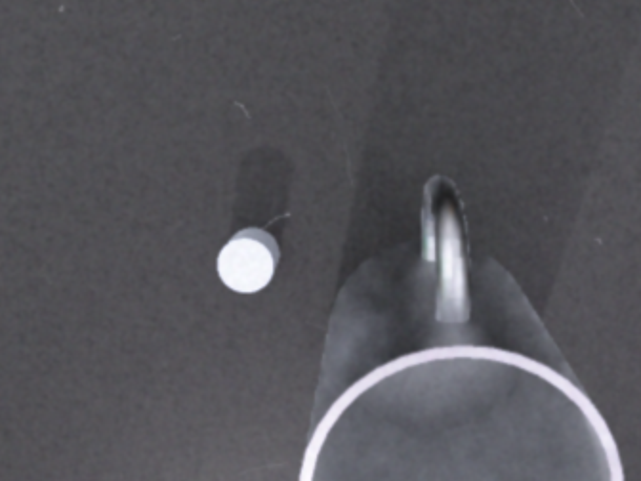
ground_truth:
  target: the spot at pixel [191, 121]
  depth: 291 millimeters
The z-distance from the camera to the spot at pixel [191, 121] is 291 millimeters.
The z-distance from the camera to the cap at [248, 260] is 285 millimeters.
